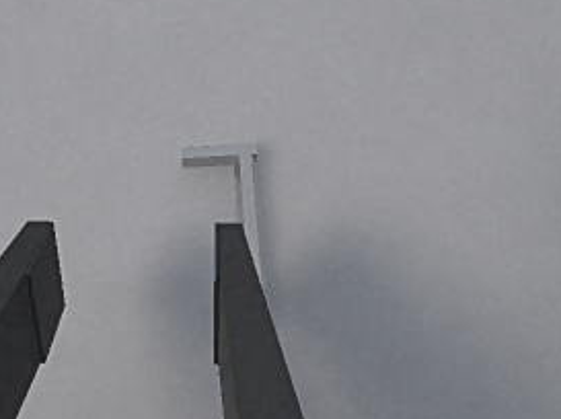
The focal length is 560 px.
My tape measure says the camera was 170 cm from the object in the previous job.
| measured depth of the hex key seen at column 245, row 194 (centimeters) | 14.6 |
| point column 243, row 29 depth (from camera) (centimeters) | 17.3 |
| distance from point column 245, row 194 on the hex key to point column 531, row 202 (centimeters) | 7.4 |
